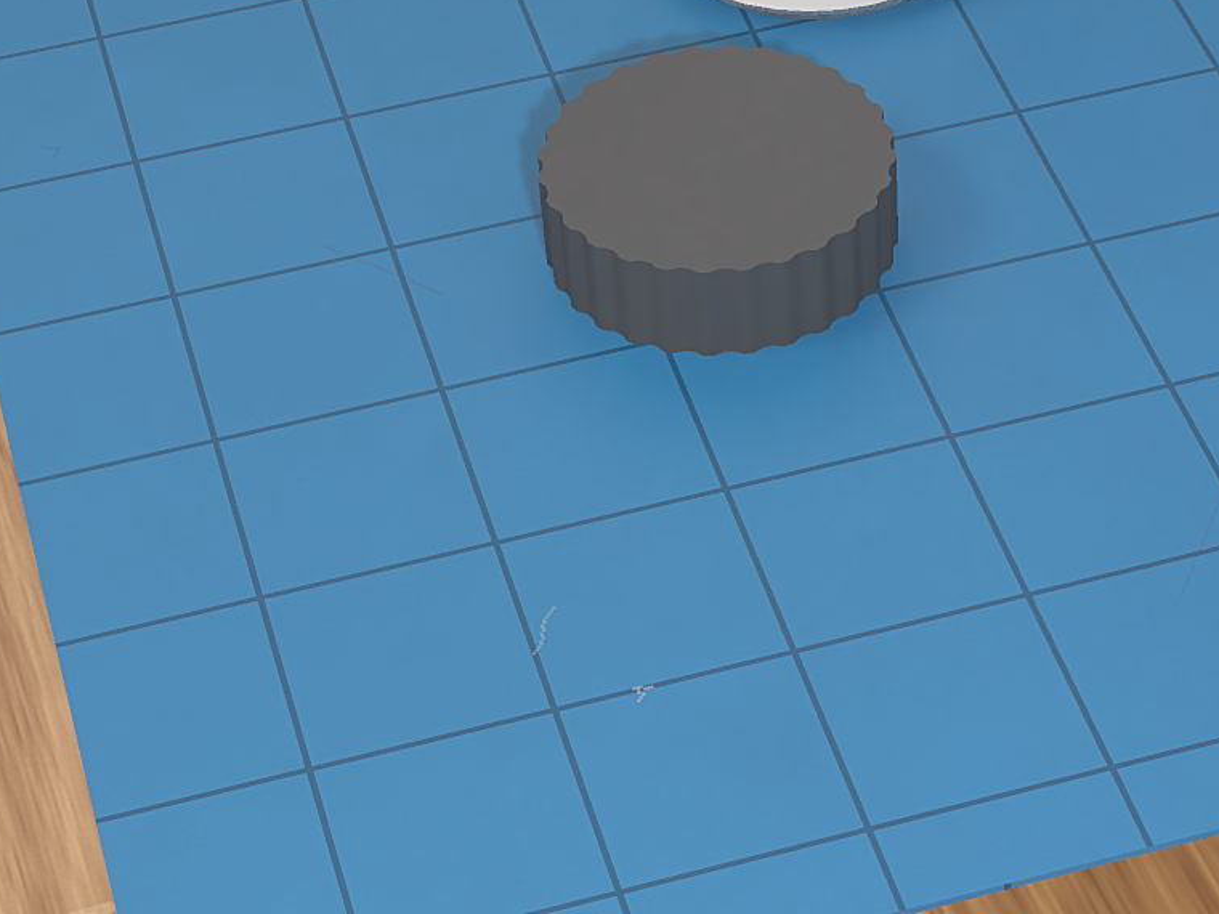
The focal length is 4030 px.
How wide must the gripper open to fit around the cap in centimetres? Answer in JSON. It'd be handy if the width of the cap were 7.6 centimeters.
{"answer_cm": 5.9}
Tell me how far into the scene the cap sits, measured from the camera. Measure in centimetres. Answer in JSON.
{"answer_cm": 67.1}
